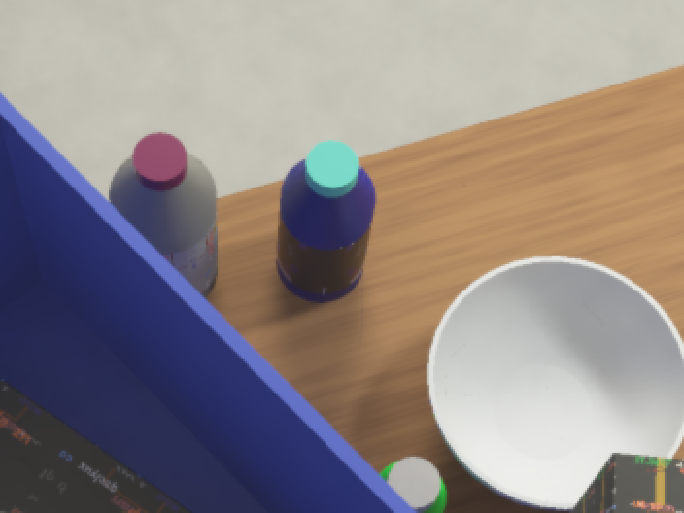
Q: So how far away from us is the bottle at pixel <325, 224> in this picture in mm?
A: 981 mm
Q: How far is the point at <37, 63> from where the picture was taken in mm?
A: 2125 mm
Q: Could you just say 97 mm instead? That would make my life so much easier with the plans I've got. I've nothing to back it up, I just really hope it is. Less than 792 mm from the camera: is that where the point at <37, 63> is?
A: no
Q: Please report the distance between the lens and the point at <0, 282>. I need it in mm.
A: 1024 mm
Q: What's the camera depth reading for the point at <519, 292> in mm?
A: 1047 mm
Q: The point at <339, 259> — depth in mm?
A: 1016 mm
